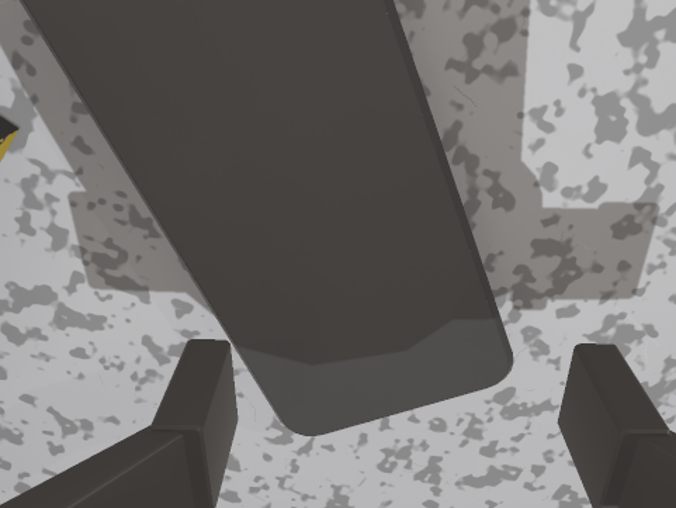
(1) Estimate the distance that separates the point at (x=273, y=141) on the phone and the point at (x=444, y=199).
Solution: 4 cm.
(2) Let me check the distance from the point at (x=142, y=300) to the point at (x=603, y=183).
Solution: 13 cm.
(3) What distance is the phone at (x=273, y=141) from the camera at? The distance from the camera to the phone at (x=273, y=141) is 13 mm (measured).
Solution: I think there's been a mix-up: it looks like 13 cm, not 13 mm.
